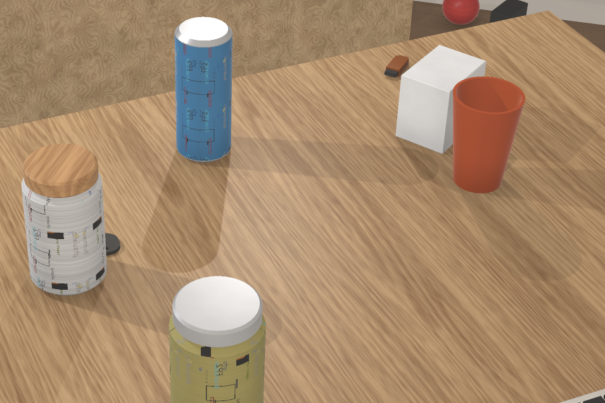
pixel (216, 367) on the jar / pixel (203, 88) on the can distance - 0.389 m
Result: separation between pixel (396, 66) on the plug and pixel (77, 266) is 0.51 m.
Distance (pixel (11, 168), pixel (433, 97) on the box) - 0.43 m
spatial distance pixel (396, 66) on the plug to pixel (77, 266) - 0.51 m
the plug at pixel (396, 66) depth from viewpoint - 1.526 m
